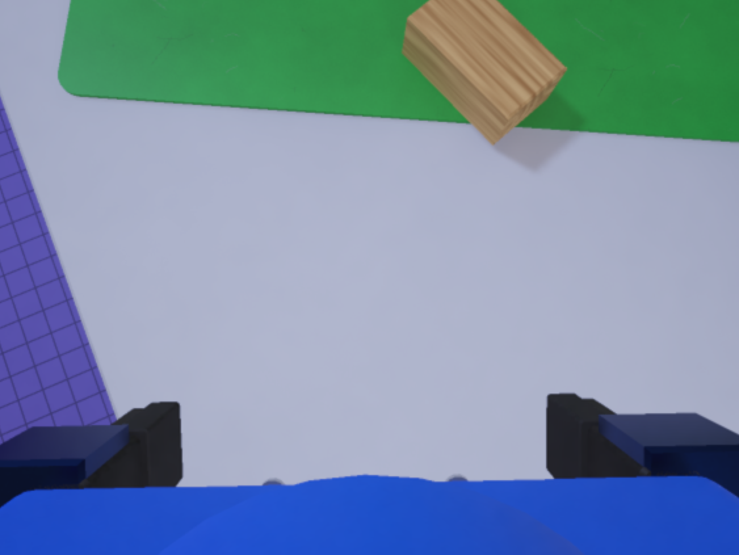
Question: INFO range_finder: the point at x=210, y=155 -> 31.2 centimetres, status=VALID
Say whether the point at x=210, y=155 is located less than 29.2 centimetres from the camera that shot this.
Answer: no

